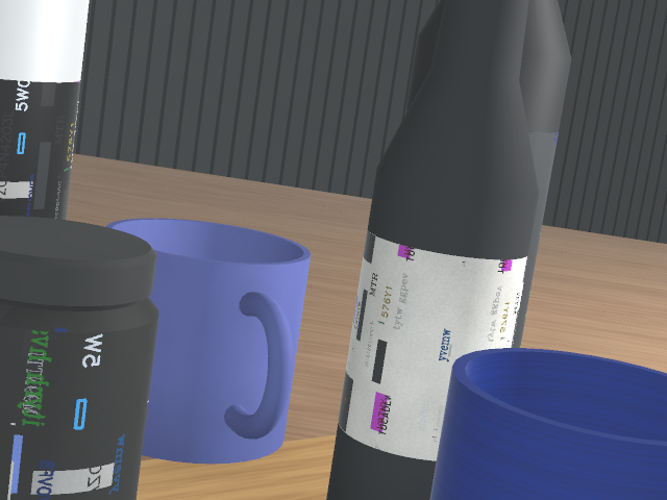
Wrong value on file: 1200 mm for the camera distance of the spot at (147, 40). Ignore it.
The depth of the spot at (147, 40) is 3068 mm.
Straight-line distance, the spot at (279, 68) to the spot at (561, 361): 2998 mm.
